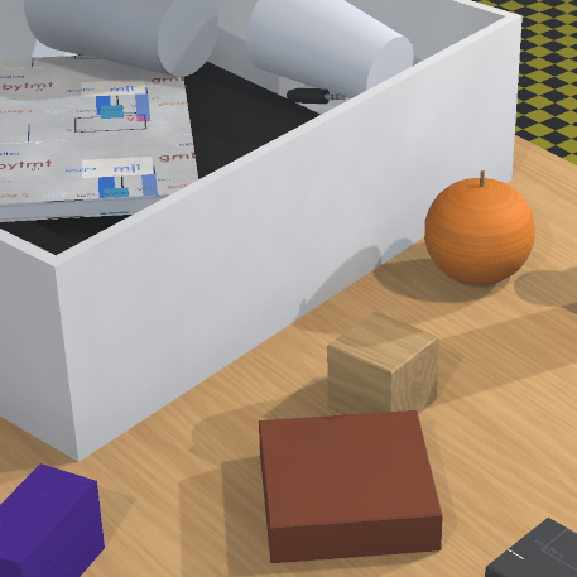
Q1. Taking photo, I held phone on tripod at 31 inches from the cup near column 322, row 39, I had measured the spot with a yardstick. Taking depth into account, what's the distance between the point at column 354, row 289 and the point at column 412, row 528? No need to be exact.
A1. 8 inches.

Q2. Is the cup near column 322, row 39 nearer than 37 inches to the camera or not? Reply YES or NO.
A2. YES.

